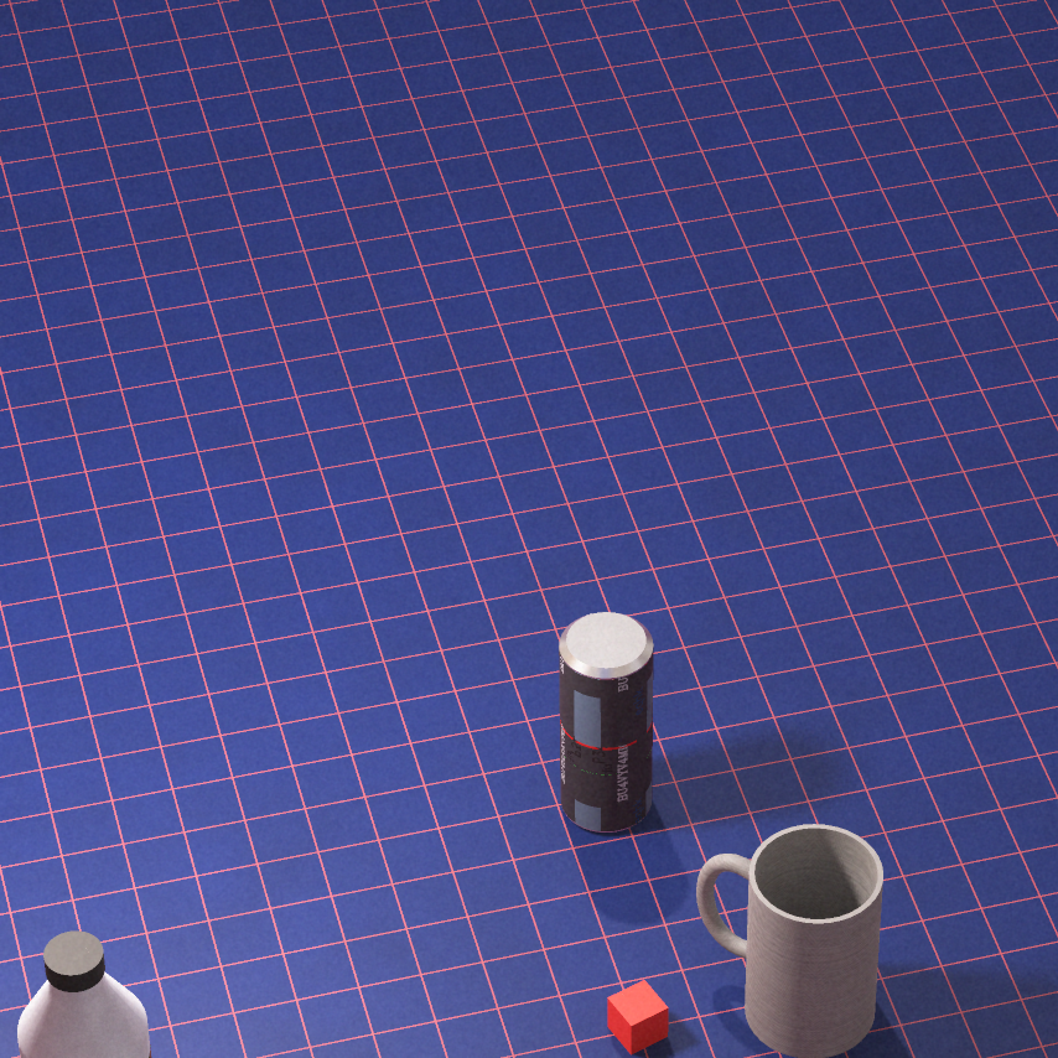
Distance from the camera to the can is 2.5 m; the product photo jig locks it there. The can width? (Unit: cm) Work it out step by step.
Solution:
Depth = 250.0 cm (from the question)
Endpoints: (560, 722), (652, 722)
Size in the image = 652 − 560 = 92 px
Focal length ≈ 4490 px
Actual size = depth × size in the image ÷ focal length = 250.0 × 92 ÷ 4490 = 5.1 cm
